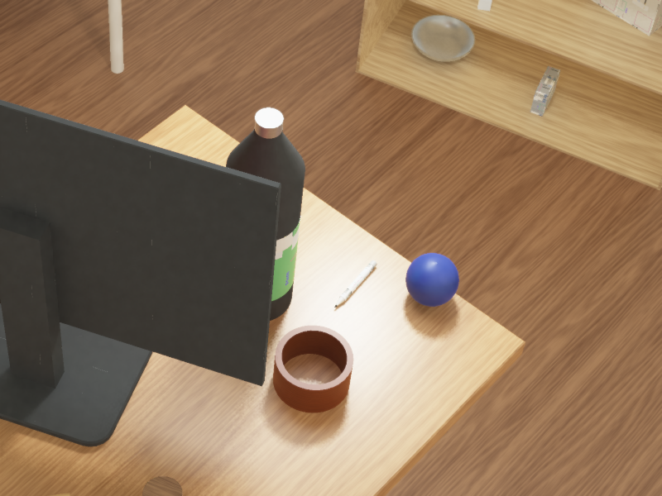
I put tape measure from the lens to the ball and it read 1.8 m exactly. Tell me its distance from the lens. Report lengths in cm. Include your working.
Distance from the camera = 180.0 cm (your figure)
So the depth is 180.0 cm.
